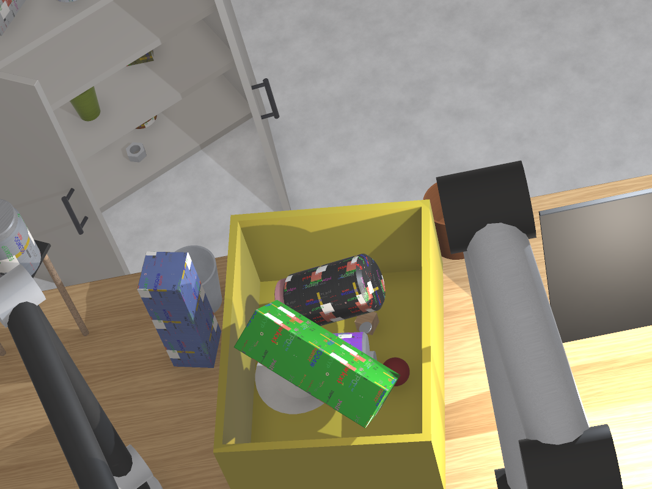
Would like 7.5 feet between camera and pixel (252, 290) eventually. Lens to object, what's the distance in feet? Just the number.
8.7
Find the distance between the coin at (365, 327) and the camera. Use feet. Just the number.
8.2
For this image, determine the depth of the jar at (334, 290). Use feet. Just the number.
8.2
